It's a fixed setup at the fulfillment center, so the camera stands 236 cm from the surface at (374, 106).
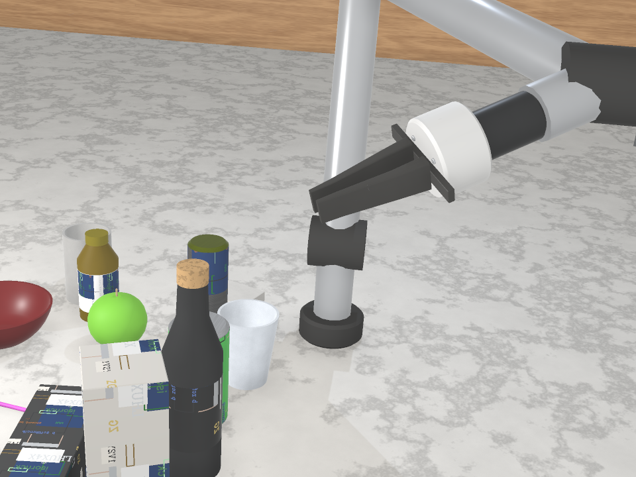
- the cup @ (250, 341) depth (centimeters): 95.6
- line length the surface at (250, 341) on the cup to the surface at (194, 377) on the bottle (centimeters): 18
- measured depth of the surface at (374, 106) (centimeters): 236
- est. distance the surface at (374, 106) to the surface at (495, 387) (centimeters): 144.4
